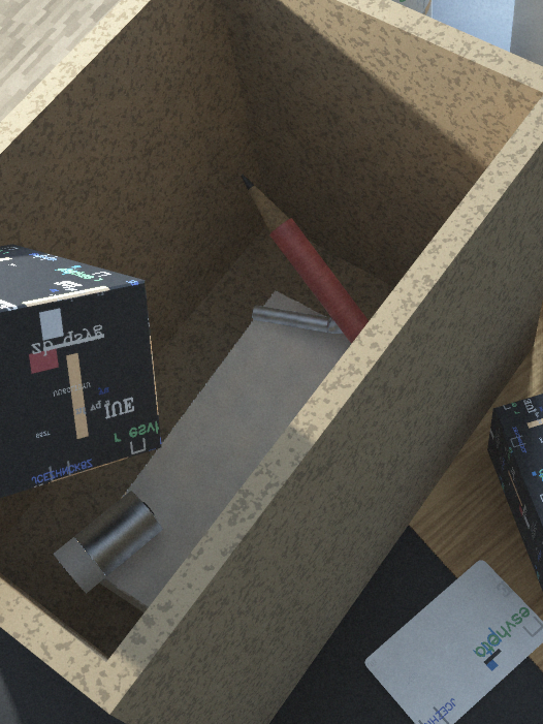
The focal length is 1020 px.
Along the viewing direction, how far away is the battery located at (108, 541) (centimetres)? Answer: About 50.7 cm.
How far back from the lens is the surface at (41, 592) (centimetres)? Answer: About 57.3 cm.
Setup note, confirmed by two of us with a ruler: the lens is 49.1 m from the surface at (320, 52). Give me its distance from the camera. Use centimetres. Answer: Roughly 49.1 cm. The 49.1 m figure must have the wrong number or unit.
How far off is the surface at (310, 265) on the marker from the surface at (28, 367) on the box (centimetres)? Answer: About 22.8 cm.
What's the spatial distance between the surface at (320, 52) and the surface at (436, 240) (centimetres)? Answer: About 14.8 cm.
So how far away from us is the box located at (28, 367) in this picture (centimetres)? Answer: About 34.9 cm.
